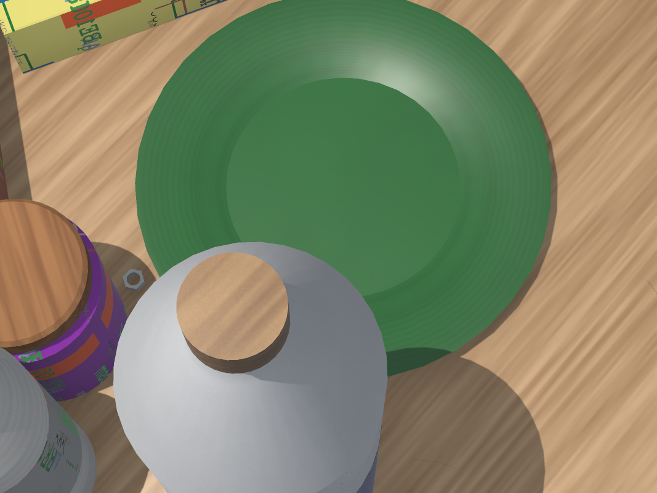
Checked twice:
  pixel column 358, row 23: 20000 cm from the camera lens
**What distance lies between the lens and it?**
I think there's been a mix-up: it looks like 73.6 cm, not 20000 cm.

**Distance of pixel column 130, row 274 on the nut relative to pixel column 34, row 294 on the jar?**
Approximately 11.2 cm.

